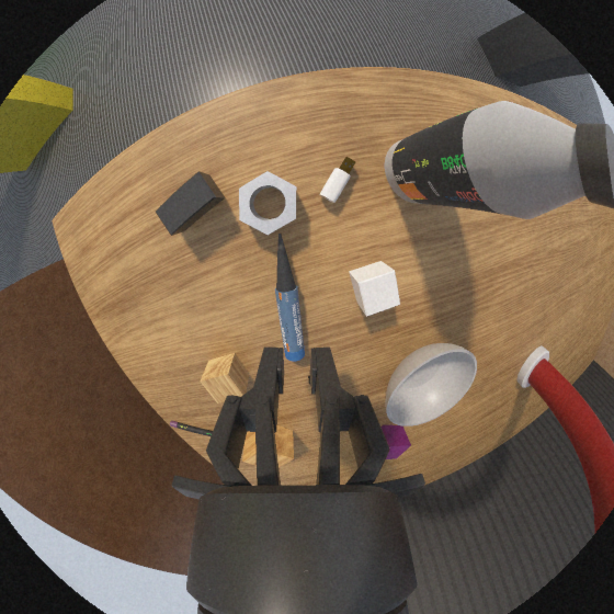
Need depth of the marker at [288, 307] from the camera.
approx. 17.6 cm

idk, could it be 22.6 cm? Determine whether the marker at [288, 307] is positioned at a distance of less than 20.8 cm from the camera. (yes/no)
yes

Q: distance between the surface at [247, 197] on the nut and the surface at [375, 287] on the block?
approx. 11.1 cm

